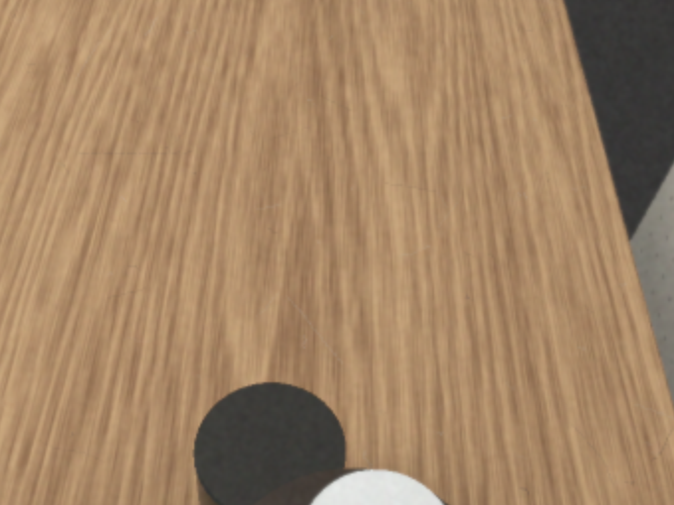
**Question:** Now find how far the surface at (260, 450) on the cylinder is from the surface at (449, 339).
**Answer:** Going straight from the surface at (260, 450) on the cylinder to the surface at (449, 339) covers 0.134 m.

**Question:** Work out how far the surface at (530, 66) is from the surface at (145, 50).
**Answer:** The vector from the surface at (530, 66) to the surface at (145, 50) has a length of 0.217 m.

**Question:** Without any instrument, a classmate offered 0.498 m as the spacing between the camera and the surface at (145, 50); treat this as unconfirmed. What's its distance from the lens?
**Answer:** The range from the camera to the surface at (145, 50) is 0.458 m.

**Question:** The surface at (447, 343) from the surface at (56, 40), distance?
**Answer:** Straight-line distance, the surface at (447, 343) to the surface at (56, 40): 0.271 m.

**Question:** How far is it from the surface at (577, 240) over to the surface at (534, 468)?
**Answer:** The segment joining the surface at (577, 240) and the surface at (534, 468) has a length of 0.125 m.

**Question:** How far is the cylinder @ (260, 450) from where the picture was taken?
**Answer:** The z-distance from the camera to the cylinder @ (260, 450) is 0.243 m.

